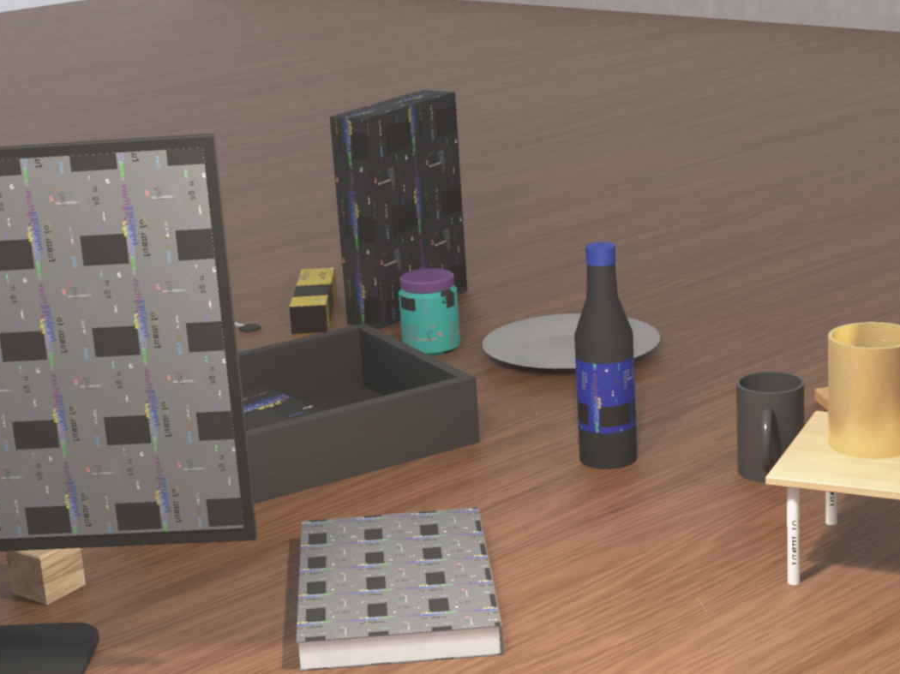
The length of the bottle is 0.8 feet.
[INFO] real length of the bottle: 0.8 feet
